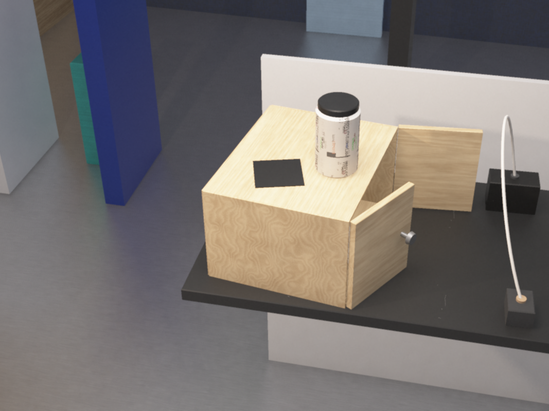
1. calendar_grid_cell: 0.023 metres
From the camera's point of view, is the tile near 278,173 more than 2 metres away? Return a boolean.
False
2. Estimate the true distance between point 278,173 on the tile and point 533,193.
As the crow flies, point 278,173 on the tile to point 533,193 is 0.6 metres.
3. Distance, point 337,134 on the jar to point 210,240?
The vector from point 337,134 on the jar to point 210,240 has a length of 0.3 metres.
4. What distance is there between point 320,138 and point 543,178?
Straight-line distance, point 320,138 to point 543,178: 0.9 metres.
